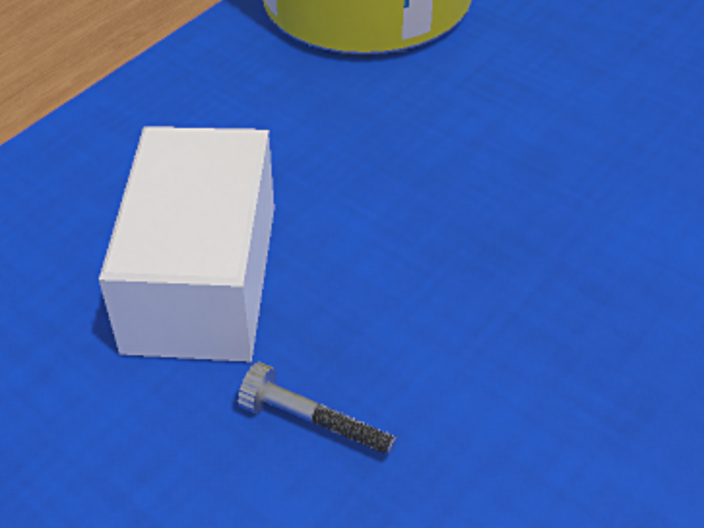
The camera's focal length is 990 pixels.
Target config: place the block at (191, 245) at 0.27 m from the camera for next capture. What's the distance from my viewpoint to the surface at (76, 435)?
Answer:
0.235 m
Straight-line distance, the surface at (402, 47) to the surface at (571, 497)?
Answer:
0.164 m
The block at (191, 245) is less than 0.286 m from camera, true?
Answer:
Yep
